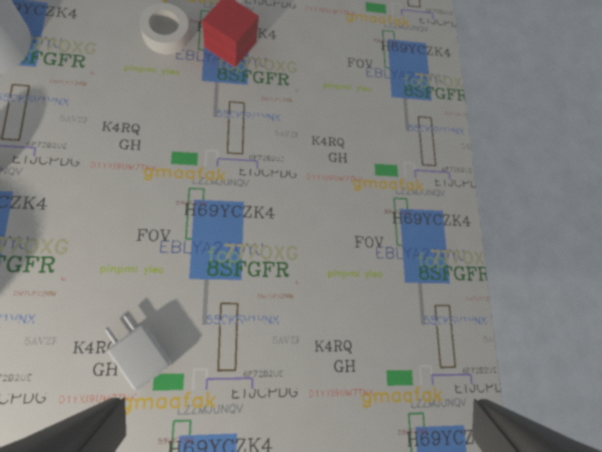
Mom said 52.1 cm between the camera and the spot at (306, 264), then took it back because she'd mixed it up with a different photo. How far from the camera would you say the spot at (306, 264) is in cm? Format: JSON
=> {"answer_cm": 44.5}
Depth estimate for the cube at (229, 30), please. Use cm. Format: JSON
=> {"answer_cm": 45.5}
